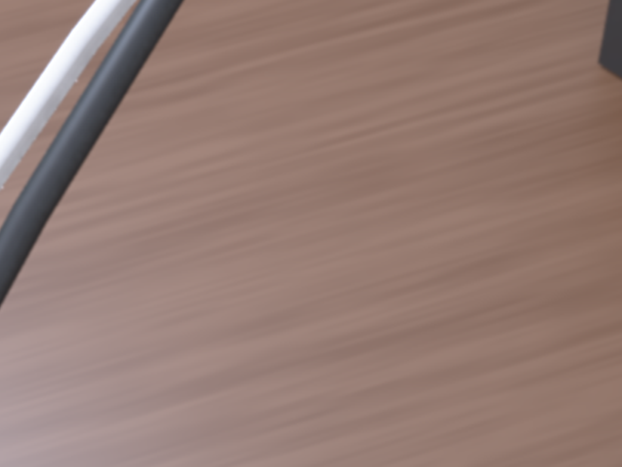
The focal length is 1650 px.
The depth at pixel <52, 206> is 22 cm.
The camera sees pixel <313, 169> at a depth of 62.8 cm.
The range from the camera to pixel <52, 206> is 22 cm.
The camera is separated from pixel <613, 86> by 64.5 cm.
